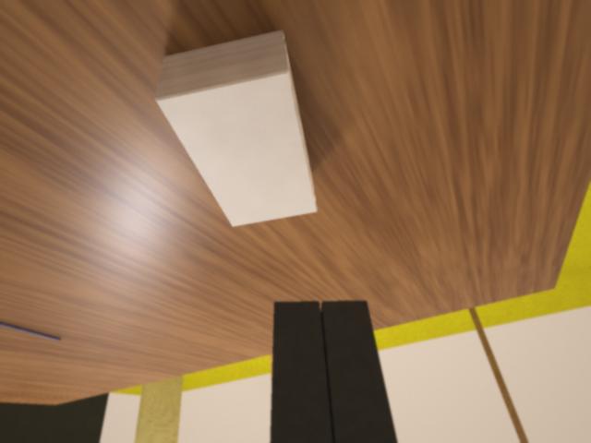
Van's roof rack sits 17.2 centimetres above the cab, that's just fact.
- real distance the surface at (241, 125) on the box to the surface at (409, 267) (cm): 28.8
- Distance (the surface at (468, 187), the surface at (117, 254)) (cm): 30
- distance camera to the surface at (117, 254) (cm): 30.2
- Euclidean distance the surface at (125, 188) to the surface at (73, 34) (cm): 10.5
